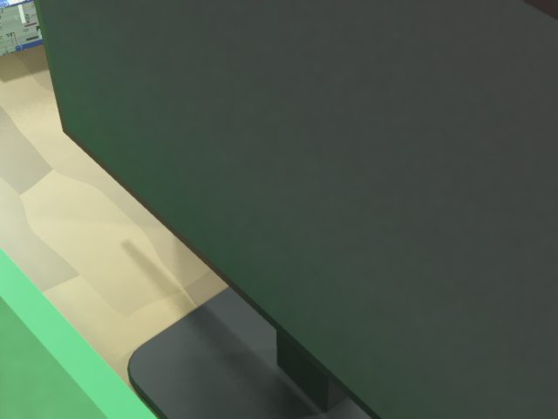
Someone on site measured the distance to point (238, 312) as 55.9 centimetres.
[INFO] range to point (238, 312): 55.9 centimetres.
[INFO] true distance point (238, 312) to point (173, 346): 4.2 centimetres.
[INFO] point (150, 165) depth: 51.5 centimetres.
